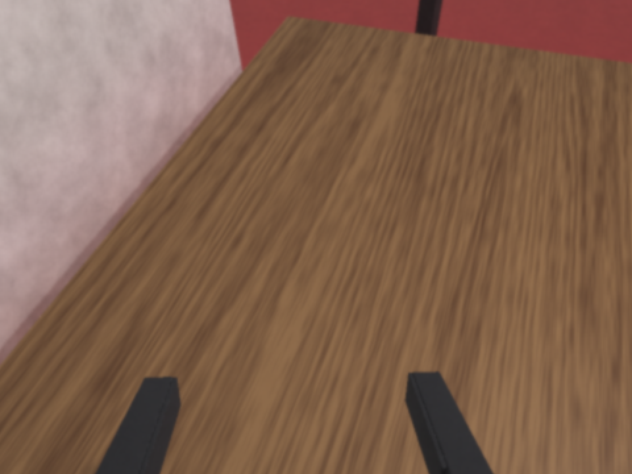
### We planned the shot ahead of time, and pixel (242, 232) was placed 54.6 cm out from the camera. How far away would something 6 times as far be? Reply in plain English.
It works out to 327.6 cm.

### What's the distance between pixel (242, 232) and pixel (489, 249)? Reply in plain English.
Measured point to point, pixel (242, 232) and pixel (489, 249) are 28.2 cm apart.

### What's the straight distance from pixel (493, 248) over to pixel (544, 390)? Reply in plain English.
Measured point to point, pixel (493, 248) and pixel (544, 390) are 16.2 cm apart.

